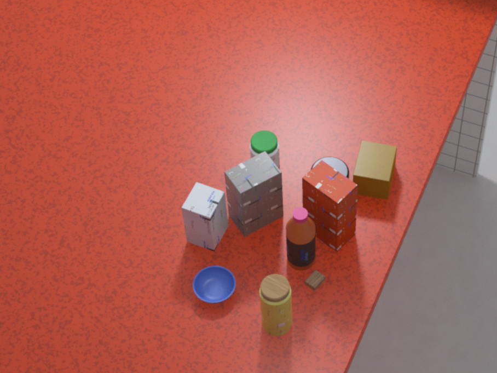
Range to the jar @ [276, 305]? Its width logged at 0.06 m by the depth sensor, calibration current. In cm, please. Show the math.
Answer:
True span ≈ 6.0 cm (as stated)
Edges: (260, 305), (291, 304)
Apparent span = √((291 - 260)² + (305 - 304)²) = 31 px
Focal length ≈ 1210 px
Distance from the camera = focal length × true span / apparent span = 1210 × 6.0 / 31 = 234.2 cm
